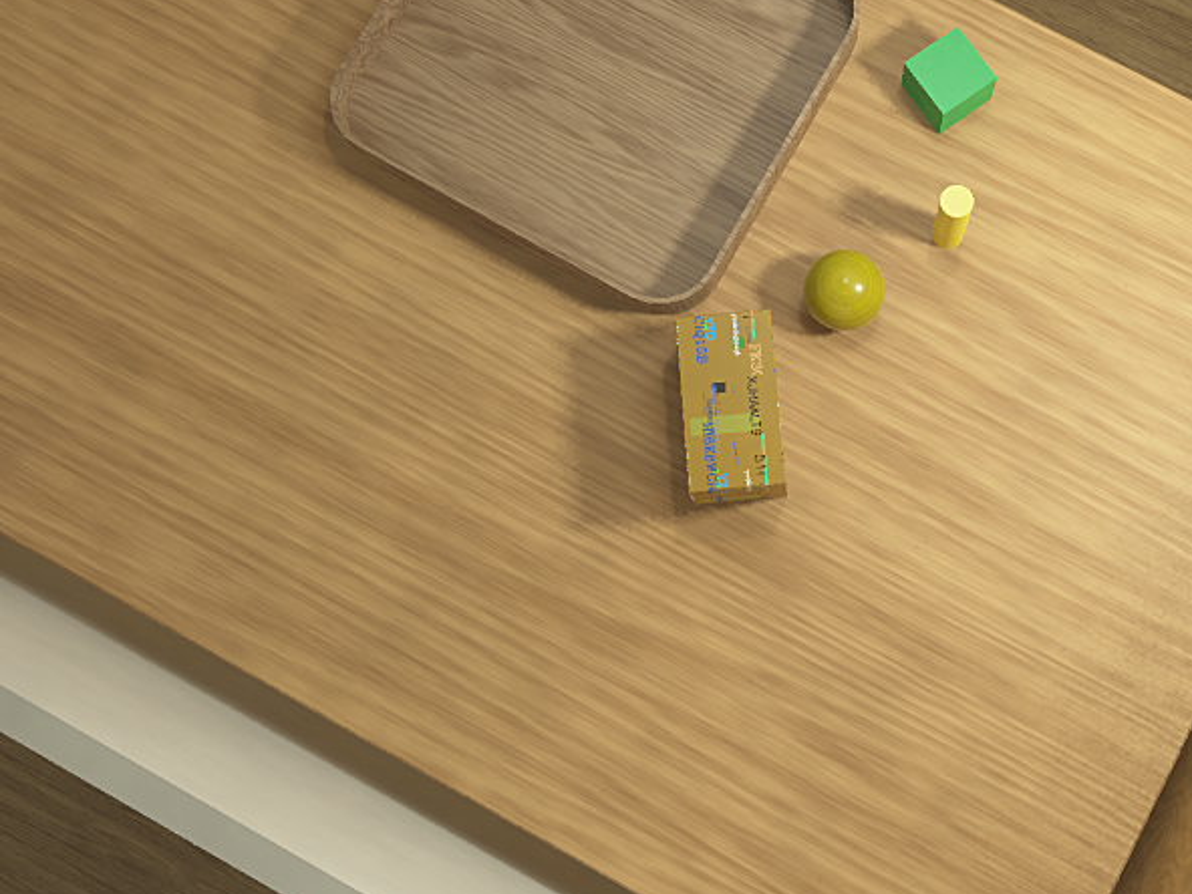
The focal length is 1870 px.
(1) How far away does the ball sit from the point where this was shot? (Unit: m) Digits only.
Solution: 1.27
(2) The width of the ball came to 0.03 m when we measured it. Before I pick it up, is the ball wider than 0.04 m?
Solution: no
